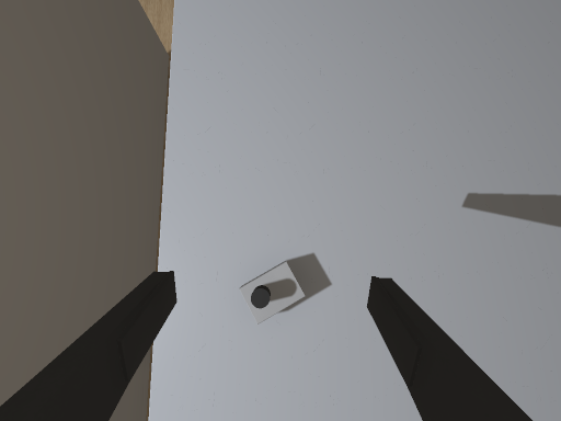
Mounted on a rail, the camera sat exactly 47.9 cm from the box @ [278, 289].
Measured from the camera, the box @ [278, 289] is 47.9 cm away.
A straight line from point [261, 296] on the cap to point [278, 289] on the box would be 5.3 cm long.
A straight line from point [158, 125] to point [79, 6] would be 65.5 cm long.
